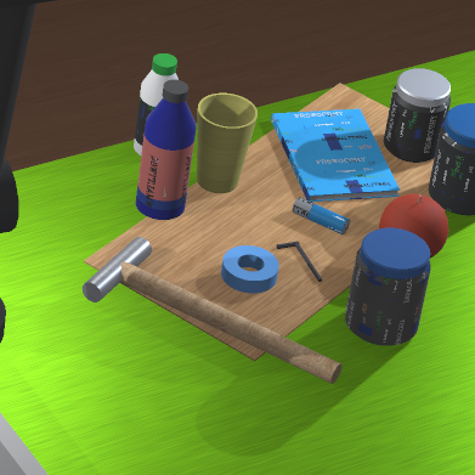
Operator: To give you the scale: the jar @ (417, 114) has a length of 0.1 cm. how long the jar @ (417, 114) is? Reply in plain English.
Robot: Roughly 0.1 m. The 0.1 cm figure must have the wrong number or unit.
